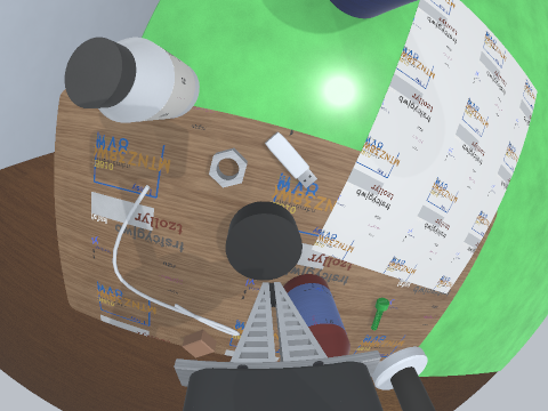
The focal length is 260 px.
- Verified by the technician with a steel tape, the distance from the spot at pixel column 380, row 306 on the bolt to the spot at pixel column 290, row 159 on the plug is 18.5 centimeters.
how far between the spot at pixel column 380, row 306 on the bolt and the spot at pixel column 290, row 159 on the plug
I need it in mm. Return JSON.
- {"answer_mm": 185}
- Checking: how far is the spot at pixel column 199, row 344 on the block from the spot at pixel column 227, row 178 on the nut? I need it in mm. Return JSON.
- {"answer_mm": 183}
